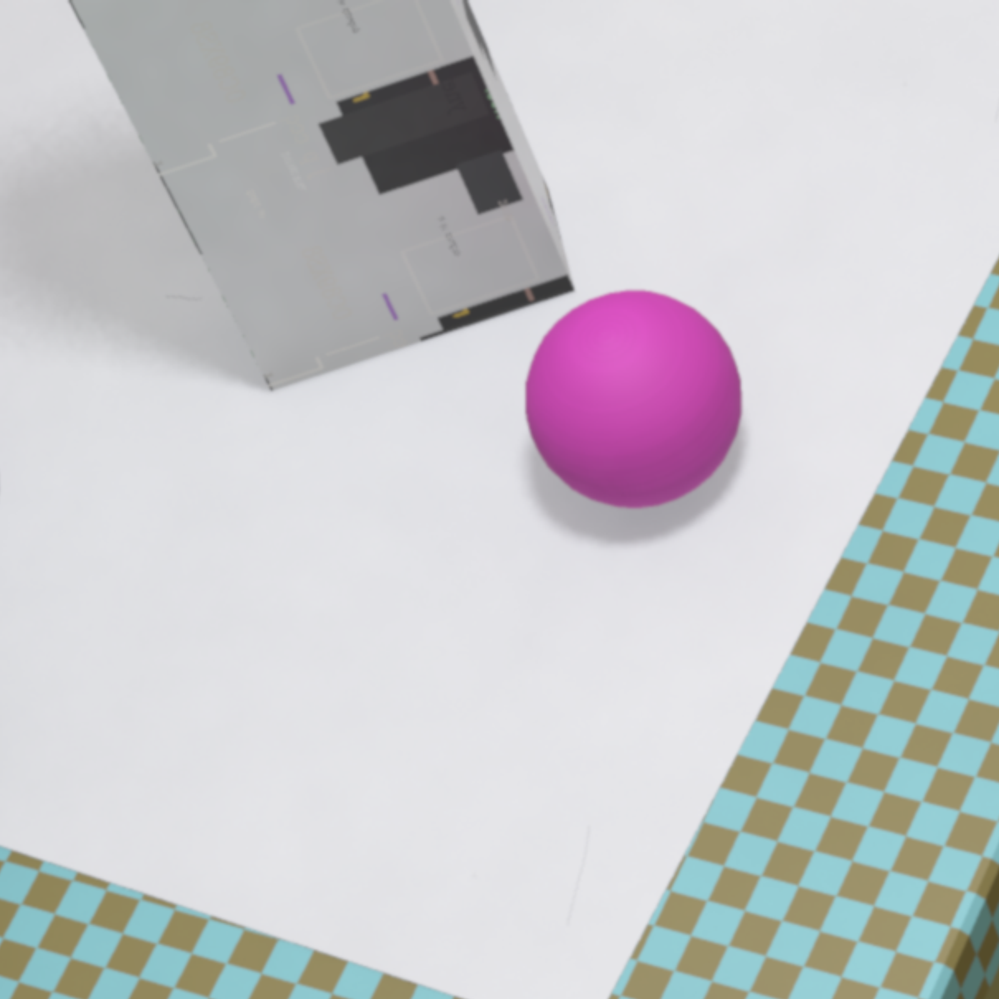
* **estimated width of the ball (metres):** 0.05
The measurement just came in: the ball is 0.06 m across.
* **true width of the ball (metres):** 0.06
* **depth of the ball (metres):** 1.51
